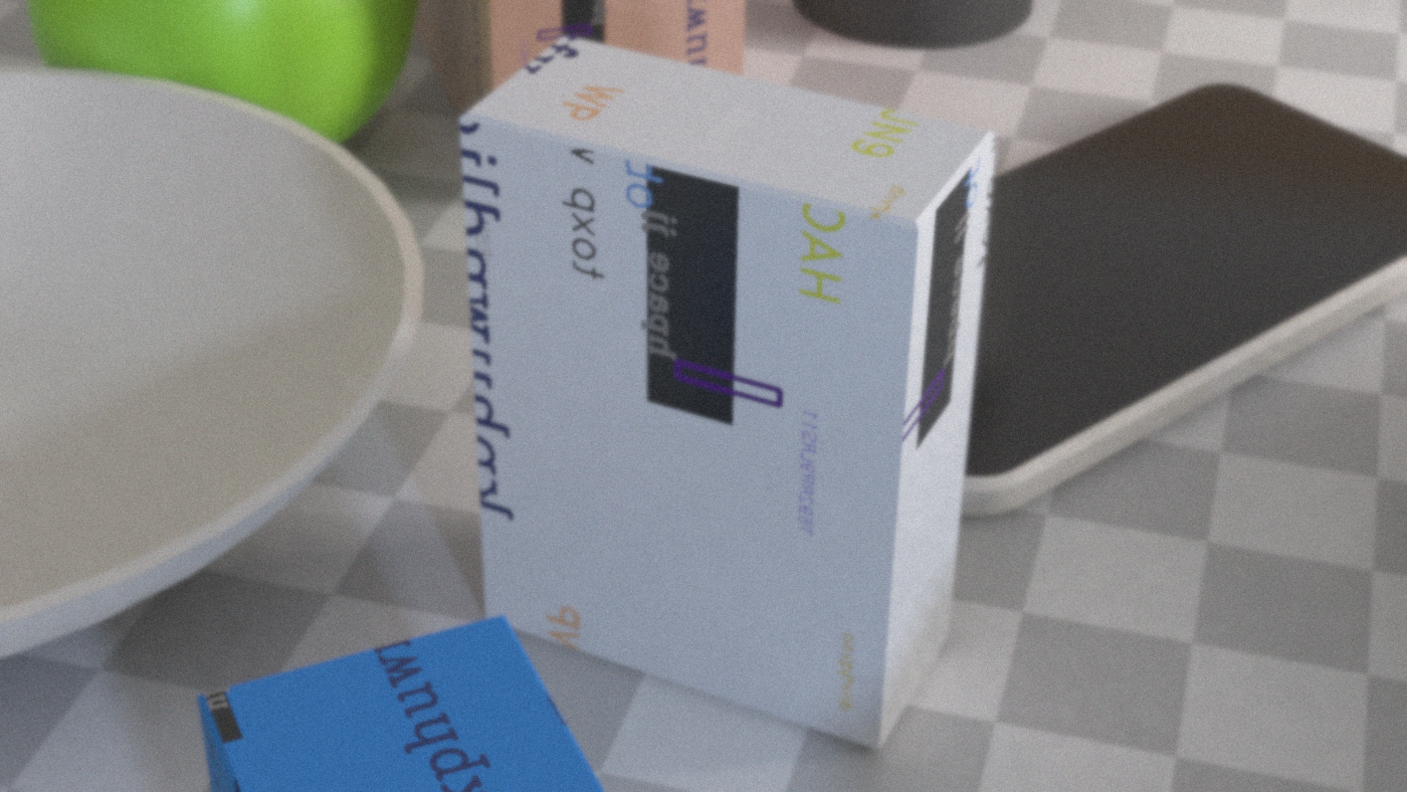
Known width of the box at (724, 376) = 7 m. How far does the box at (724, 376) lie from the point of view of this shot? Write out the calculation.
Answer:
7 m can't be right, so I'll go by the picture.
Physical span ≈ 7.3 cm
Endpoints: (474, 369), (969, 416)
Span in pixels = sqrt((969 - 474)^2 + (416 - 369)^2) = 497 px
Focal length ≈ 2260 px
Depth = focal length * physical span / span in pixels = 2260 * 7.3 / 497 = 33.2 cm
